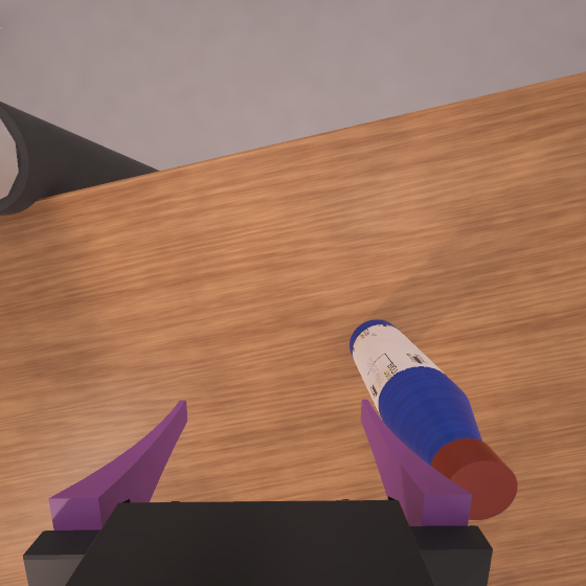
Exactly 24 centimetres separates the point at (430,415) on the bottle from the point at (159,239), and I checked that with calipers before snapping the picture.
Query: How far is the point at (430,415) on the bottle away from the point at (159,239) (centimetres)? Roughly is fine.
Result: 24 centimetres
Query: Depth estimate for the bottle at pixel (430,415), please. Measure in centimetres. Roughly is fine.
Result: 15 centimetres
